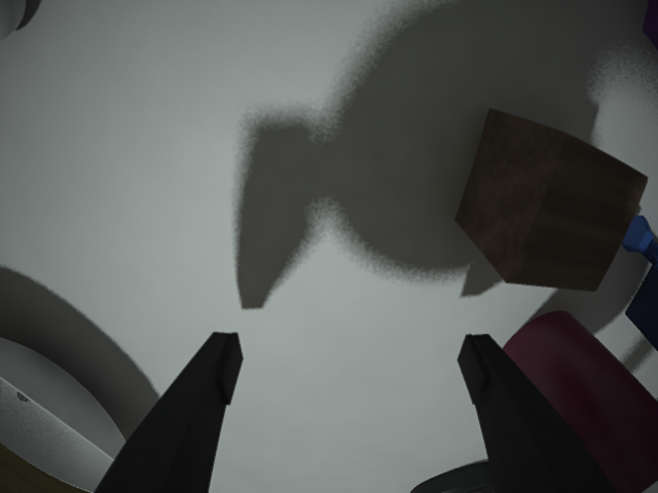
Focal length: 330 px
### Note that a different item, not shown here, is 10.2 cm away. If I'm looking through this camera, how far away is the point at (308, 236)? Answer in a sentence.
The distance between the lens and the point at (308, 236) is 10.6 cm.

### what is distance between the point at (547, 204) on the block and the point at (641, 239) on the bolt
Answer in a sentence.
The Euclidean distance from the point at (547, 204) on the block to the point at (641, 239) on the bolt measures 9.4 cm.

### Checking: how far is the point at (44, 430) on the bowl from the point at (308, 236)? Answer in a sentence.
The direct distance between the point at (44, 430) on the bowl and the point at (308, 236) works out to 25.8 cm.

